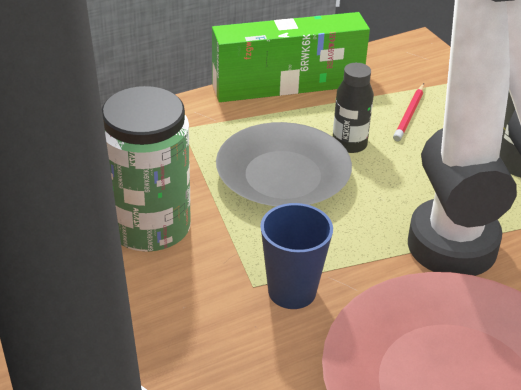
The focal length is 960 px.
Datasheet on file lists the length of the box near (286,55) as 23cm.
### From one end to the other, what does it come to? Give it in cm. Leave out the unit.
23

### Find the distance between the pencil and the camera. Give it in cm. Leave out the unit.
137.9

